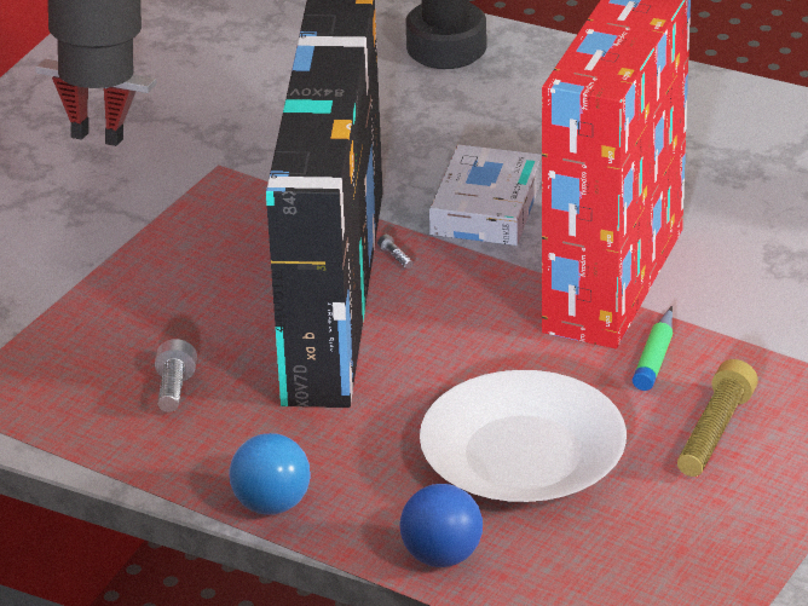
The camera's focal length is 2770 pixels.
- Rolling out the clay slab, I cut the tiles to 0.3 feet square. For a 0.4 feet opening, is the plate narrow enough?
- no
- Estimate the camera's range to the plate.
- 6.6 feet
